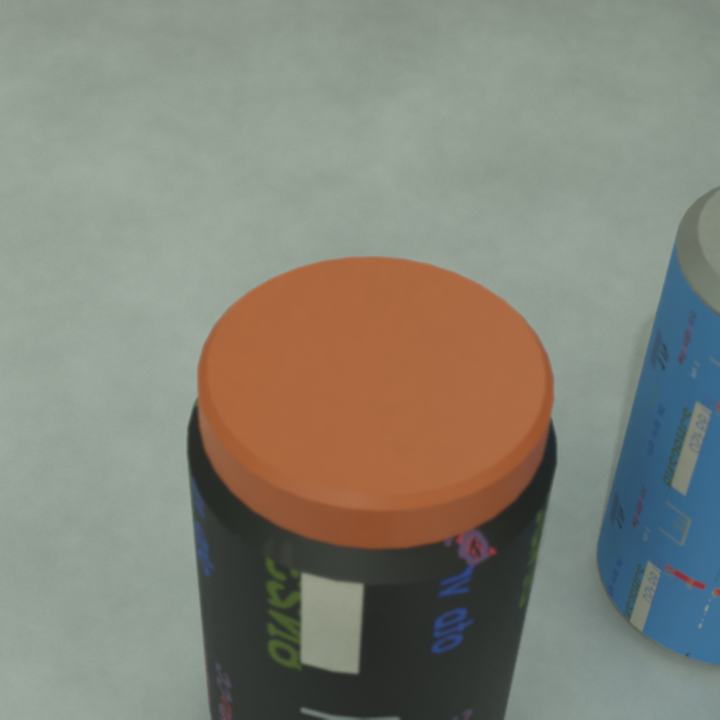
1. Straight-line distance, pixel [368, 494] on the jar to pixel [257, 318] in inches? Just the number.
2
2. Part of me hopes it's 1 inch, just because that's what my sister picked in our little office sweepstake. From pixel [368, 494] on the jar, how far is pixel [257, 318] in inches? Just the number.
2
